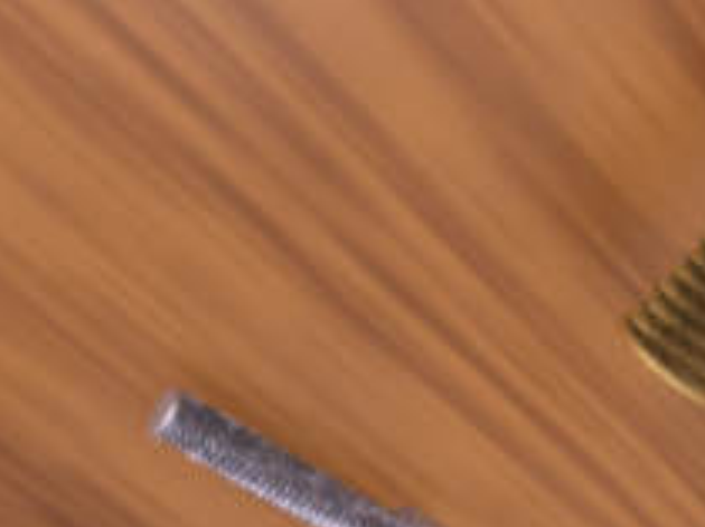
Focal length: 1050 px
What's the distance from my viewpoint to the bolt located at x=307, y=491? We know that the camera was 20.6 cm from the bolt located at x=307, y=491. 20.6 cm.
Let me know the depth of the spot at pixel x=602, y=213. 19.8 cm.
